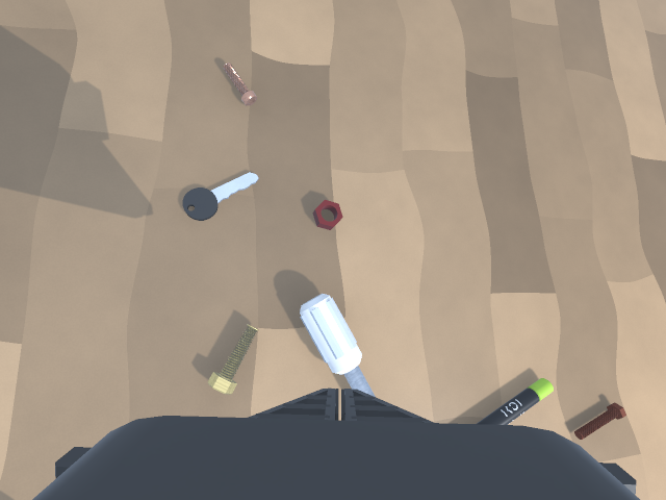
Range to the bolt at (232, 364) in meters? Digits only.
0.187

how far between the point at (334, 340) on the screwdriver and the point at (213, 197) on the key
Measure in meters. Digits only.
0.109

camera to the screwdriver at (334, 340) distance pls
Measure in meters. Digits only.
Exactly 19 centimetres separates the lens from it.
0.19

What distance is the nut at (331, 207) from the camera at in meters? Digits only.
0.222

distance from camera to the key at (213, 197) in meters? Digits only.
0.207

